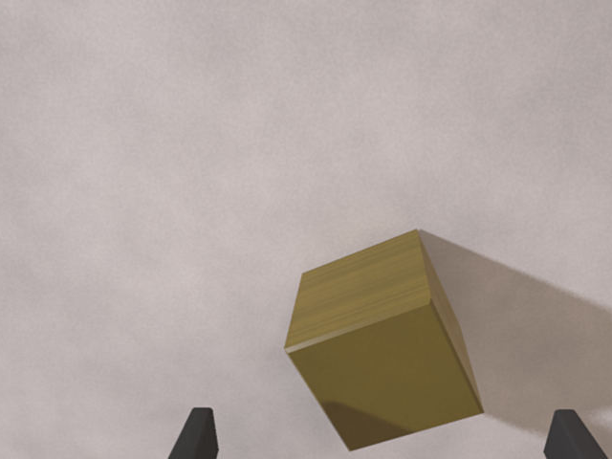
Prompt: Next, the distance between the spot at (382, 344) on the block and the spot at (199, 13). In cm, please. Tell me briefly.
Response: I'd say 9.2 cm.

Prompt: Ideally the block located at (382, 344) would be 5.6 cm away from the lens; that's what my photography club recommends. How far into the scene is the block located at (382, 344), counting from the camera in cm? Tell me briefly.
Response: Approximately 11.2 cm.

